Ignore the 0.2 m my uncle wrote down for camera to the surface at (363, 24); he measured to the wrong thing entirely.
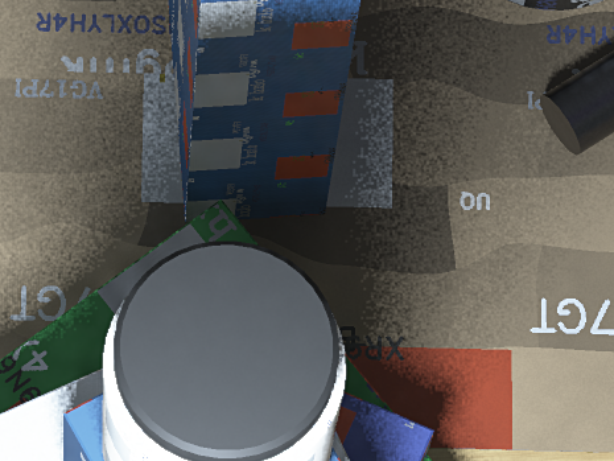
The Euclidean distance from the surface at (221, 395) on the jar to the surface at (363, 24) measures 0.4 m.
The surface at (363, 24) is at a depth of 1.8 m.
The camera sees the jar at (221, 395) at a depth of 1.4 m.
